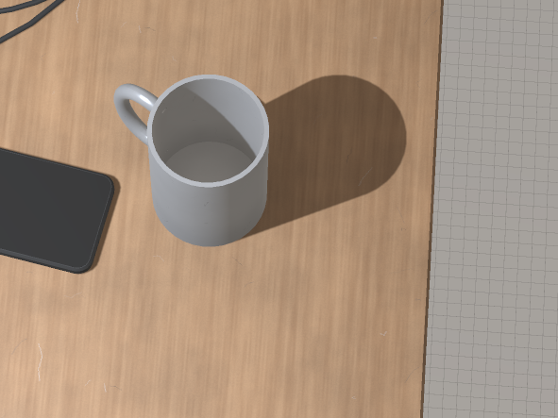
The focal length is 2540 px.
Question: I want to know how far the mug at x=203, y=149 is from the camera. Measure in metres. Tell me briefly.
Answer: Approximately 1.7 m.

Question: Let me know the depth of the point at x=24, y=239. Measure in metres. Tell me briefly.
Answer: Somewhere near 1.6 m.

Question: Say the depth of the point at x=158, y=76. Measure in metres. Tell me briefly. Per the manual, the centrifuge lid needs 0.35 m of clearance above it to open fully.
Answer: Around 1.7 m.

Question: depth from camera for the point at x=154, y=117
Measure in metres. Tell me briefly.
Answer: Roughly 1.6 m from the viewpoint.

